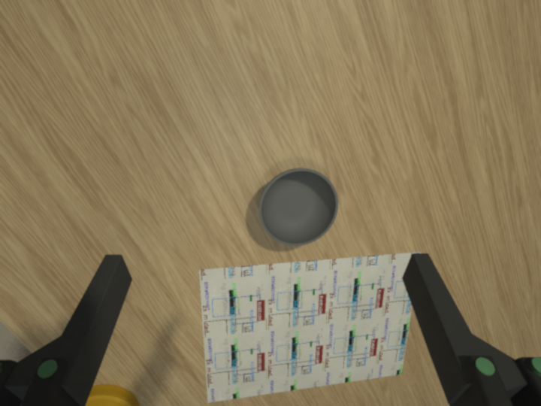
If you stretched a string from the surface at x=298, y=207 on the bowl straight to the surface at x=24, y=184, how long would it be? around 29.4 centimetres
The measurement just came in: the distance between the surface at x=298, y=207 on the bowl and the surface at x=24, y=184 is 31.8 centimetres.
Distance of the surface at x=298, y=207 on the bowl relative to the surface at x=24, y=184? 31.8 centimetres
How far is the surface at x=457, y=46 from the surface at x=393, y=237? around 25.7 centimetres
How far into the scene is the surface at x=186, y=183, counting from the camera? around 41.2 centimetres
